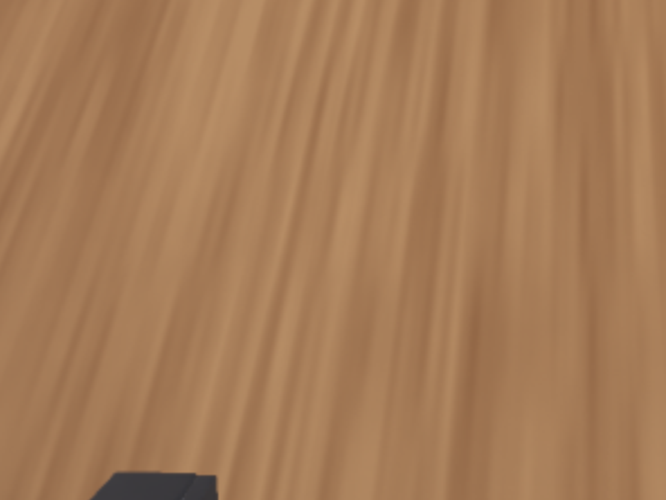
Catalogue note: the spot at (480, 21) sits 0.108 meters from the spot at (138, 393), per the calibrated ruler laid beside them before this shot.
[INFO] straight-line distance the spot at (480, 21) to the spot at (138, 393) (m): 0.108
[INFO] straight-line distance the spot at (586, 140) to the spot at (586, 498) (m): 0.077
